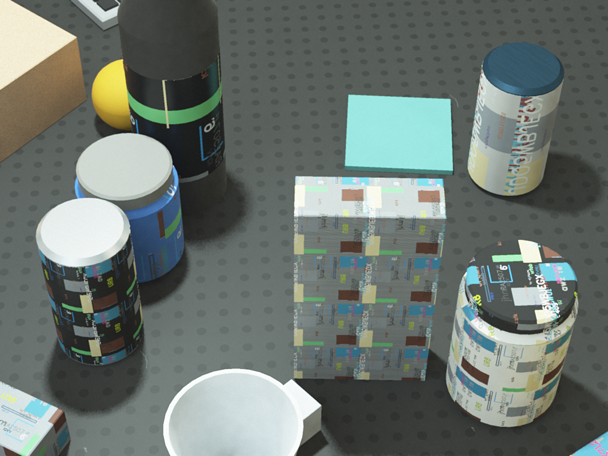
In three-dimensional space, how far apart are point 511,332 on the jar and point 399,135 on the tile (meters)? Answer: 0.329 m.
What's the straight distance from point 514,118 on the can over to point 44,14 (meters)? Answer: 0.506 m.
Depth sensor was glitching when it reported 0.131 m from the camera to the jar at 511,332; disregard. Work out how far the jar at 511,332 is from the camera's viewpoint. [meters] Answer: 0.831 m.
